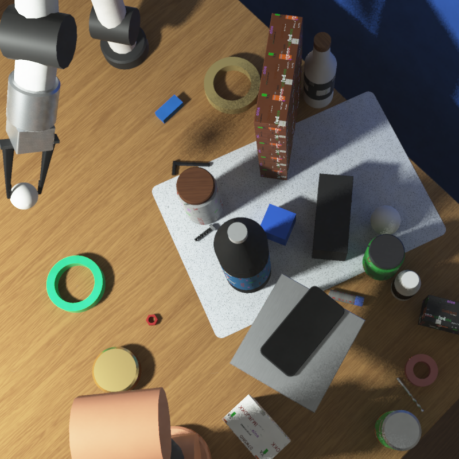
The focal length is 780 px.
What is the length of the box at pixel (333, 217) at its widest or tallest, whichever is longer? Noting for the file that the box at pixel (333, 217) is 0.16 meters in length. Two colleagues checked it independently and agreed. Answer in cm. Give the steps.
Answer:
Physical size = 16.0 cm (as stated)
No estimate is needed, so the answer is 16.0 cm.
